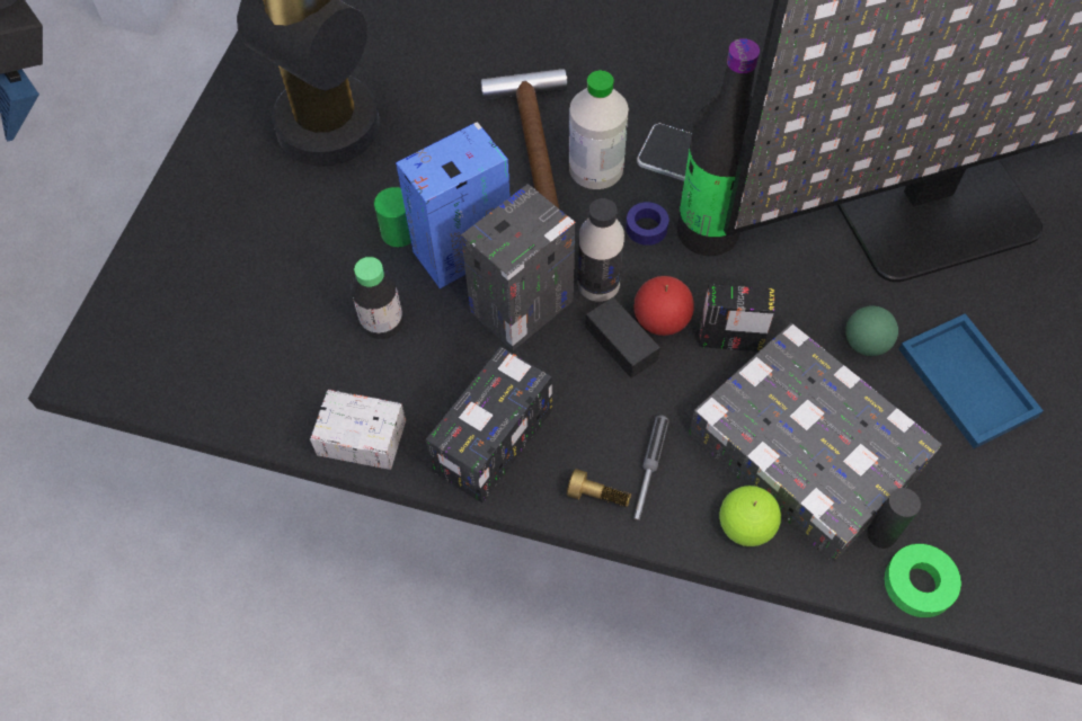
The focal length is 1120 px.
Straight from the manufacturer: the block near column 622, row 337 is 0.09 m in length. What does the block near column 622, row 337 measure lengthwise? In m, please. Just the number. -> 0.09
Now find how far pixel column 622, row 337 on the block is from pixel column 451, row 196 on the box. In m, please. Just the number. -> 0.25
